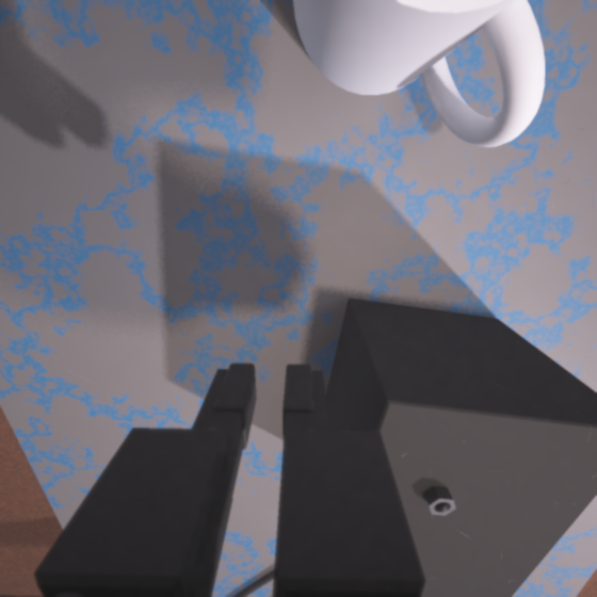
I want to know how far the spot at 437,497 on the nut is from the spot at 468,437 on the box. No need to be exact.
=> 3 cm
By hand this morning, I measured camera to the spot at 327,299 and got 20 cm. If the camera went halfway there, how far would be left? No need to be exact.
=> 10 cm
